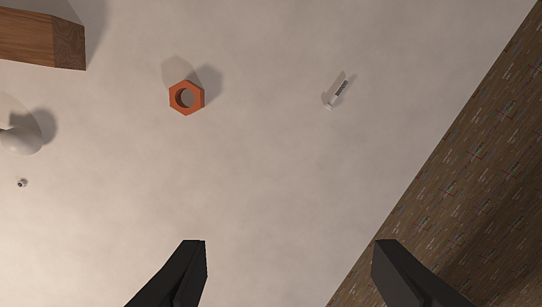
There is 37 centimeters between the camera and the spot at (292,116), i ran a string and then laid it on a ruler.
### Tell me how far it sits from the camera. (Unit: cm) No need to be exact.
37 centimeters

